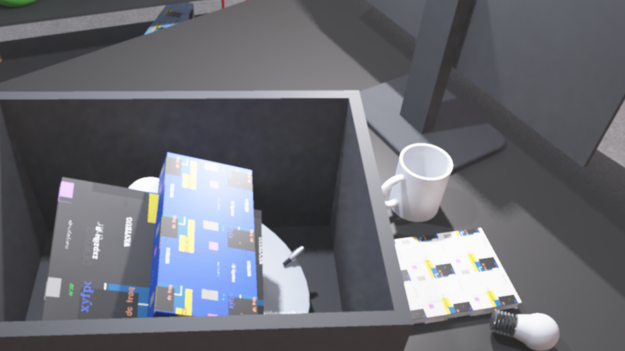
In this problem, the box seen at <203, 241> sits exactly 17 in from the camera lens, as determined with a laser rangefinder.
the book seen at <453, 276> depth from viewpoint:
23.5 in.
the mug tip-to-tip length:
3.3 in.
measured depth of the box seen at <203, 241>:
17 in.
